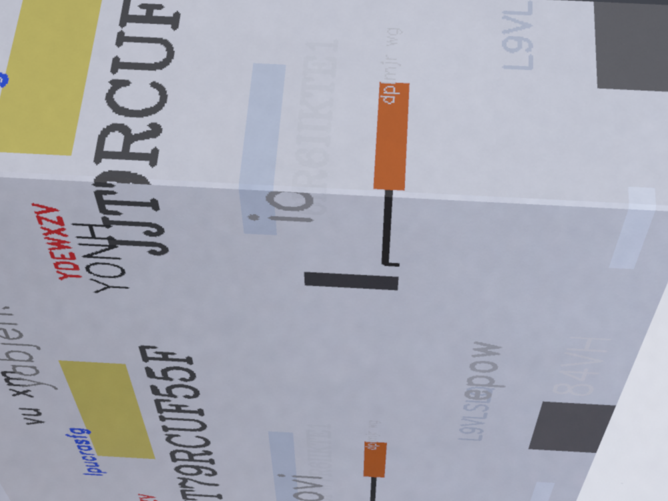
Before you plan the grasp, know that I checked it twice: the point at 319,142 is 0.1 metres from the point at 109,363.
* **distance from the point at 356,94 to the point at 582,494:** 0.307 metres.
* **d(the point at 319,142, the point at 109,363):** 0.1 metres.
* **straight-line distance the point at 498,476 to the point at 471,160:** 0.146 metres.
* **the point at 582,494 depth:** 0.541 metres.
